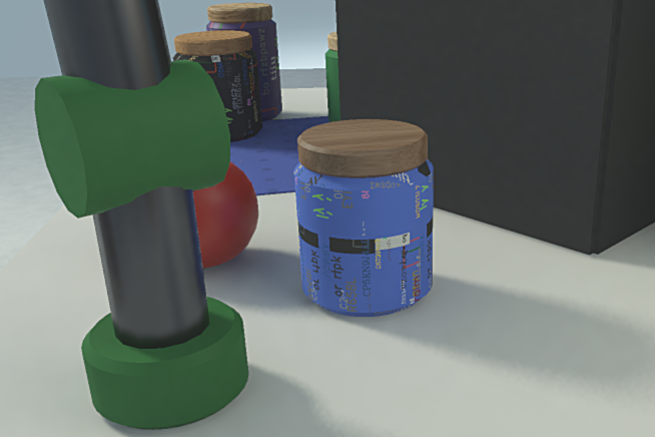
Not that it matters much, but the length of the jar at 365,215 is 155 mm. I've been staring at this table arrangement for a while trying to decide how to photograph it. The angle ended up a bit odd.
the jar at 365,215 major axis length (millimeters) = 155
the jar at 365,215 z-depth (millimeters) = 543
